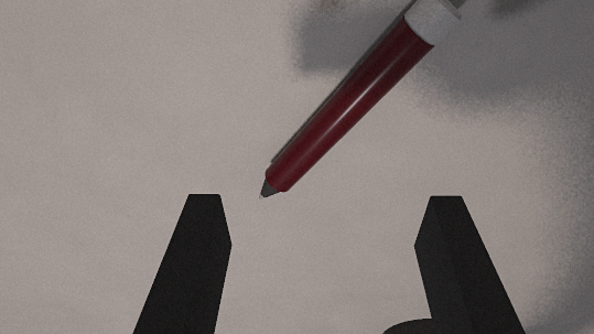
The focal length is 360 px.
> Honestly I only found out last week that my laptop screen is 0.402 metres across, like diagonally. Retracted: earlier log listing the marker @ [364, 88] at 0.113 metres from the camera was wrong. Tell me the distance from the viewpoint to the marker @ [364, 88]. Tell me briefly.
The marker @ [364, 88] sits about 0.155 metres away.
